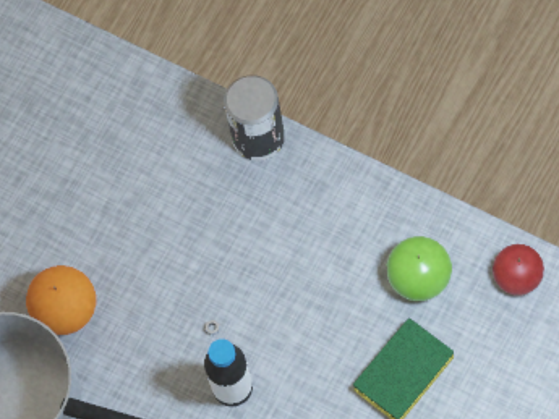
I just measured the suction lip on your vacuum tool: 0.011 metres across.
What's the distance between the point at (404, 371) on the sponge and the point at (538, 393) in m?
0.16 metres
